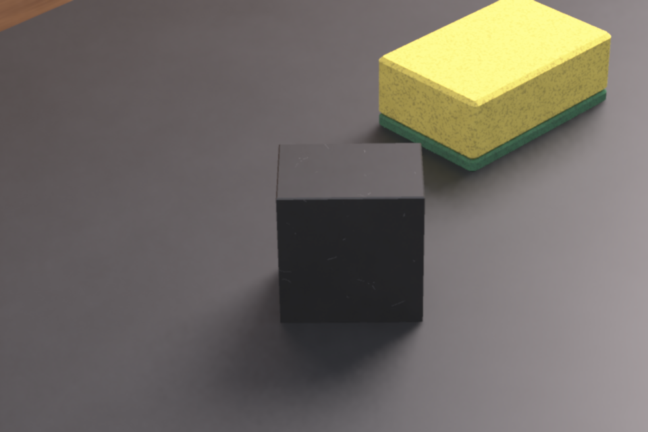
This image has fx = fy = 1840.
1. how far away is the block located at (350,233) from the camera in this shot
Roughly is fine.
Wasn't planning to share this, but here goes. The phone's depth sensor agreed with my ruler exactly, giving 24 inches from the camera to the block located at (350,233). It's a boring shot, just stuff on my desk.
24 inches
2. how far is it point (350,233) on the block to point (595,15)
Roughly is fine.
10 inches
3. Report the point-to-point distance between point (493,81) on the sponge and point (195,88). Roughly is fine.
5 inches
